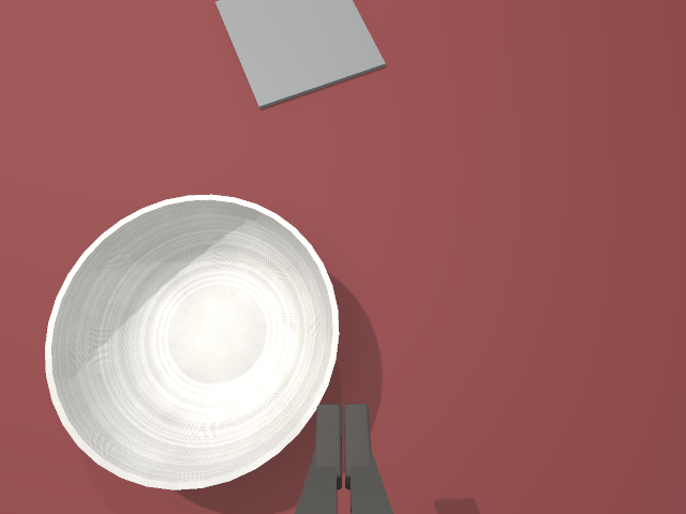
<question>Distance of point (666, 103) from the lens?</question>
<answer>27.6 cm</answer>
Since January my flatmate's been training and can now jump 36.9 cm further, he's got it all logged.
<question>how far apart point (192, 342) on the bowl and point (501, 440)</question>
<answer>18.4 cm</answer>
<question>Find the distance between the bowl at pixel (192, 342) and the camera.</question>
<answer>22.3 cm</answer>
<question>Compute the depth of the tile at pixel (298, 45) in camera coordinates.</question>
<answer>27.6 cm</answer>
